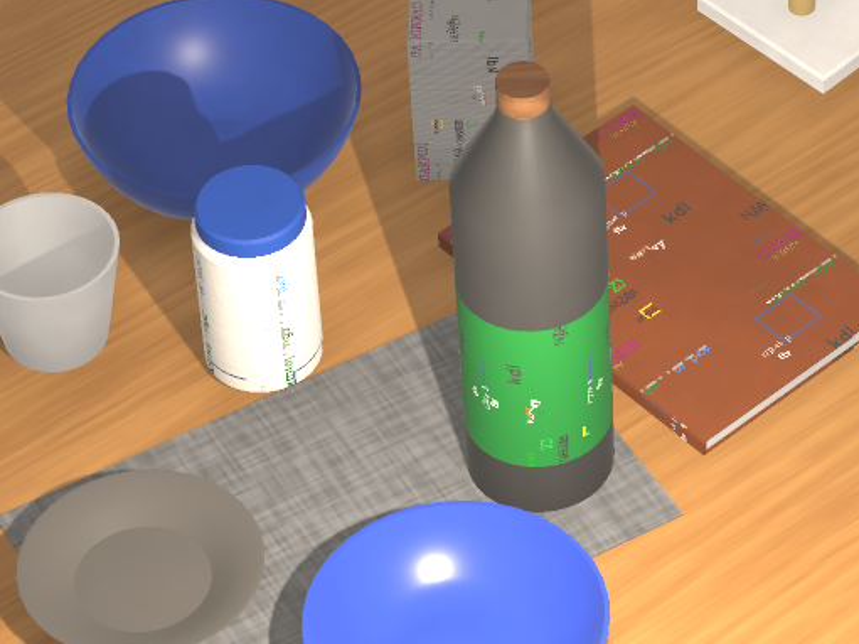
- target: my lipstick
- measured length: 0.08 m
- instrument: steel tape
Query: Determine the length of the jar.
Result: 0.14 m
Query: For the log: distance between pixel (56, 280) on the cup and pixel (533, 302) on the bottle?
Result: 0.39 m
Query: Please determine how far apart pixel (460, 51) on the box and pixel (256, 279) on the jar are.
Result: 0.22 m
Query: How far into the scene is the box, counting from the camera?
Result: 3.12 m
